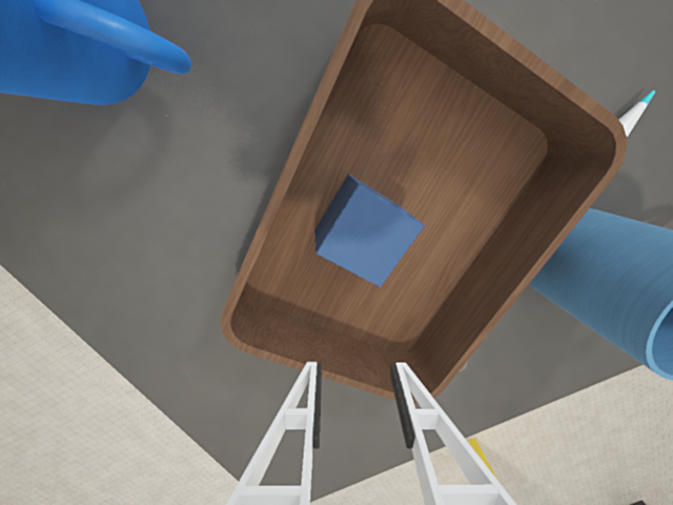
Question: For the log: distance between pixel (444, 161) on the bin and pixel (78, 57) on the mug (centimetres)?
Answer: around 19.9 centimetres

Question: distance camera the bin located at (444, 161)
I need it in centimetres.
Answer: around 20.2 centimetres

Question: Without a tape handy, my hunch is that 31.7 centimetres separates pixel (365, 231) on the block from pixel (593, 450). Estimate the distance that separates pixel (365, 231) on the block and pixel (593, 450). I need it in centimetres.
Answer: around 204.3 centimetres

